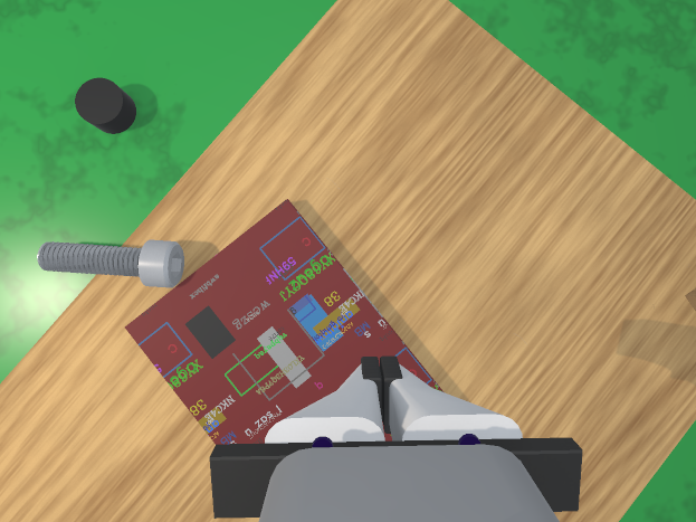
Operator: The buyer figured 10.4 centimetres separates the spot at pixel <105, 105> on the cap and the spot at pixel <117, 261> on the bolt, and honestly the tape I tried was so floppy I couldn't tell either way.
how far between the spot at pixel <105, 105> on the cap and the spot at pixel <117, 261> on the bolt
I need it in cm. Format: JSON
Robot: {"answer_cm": 10.6}
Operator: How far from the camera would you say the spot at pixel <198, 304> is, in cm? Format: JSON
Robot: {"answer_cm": 28}
